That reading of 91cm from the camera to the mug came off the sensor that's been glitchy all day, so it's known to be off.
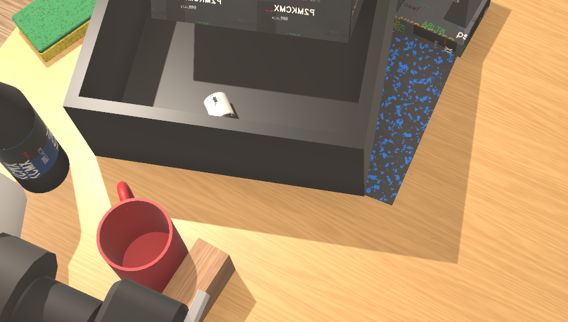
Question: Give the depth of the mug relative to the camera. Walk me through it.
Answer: Physical span ≈ 8.9 cm
Edge pixels: (102, 217), (178, 267)
Span in pixels = sqrt((178 - 102)^2 + (267 - 217)^2) = 91 px
Focal length ≈ 920 px
Depth = focal length * physical span / span in pixels = 920 * 8.9 / 91 = 90.0 cm
